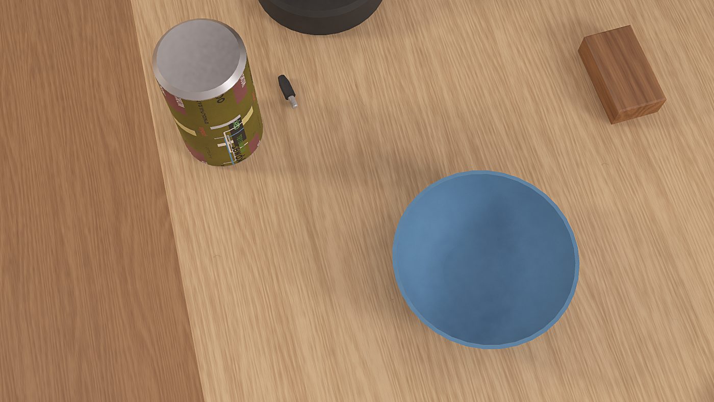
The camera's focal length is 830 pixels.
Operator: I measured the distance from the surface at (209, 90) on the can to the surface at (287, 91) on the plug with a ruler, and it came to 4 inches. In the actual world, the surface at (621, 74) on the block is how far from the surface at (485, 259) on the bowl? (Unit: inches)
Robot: Straight line: 6 inches.
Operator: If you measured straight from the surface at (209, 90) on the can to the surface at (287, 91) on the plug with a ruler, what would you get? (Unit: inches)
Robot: Straight line: 4 inches.
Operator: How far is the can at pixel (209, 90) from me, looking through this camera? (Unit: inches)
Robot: It's 17 inches away.
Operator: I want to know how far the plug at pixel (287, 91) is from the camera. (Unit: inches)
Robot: 21 inches from the camera.
